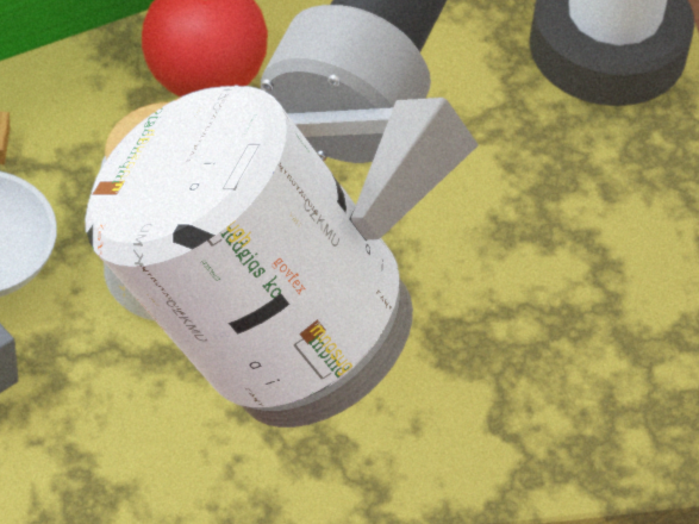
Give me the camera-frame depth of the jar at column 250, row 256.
Maybe 87.2 cm.
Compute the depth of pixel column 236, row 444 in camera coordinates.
About 124.7 cm.
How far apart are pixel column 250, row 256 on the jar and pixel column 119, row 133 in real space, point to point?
It's about 37.5 cm.
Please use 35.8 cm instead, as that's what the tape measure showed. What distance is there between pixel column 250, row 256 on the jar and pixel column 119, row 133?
I get 35.8 cm.
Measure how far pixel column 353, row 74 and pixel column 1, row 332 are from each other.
Straight line: 34.6 cm.
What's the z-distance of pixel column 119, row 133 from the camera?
It's 117.7 cm away.
